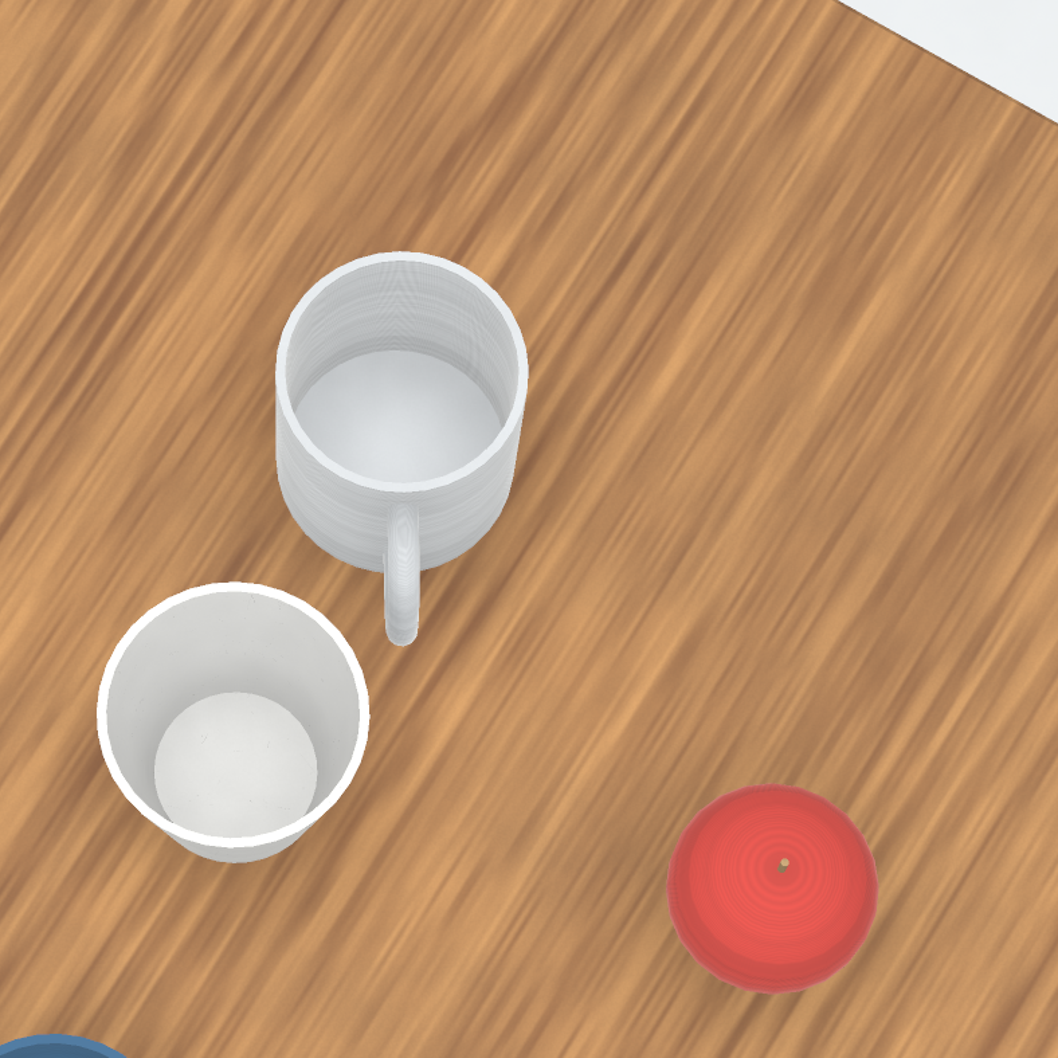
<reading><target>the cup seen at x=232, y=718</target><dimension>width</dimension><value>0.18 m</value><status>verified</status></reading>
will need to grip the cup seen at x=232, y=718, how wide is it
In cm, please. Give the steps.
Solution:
True span ≈ 18.0 cm, as given
Answer: 18.0 cm
